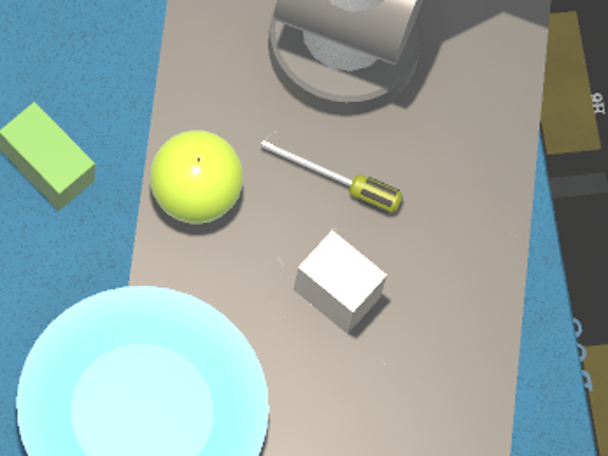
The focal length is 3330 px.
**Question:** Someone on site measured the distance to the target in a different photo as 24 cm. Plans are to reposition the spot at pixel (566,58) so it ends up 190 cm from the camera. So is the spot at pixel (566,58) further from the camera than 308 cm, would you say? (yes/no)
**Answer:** yes

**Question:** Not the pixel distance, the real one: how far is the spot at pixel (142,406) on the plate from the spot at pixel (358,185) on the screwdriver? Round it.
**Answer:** 26 cm

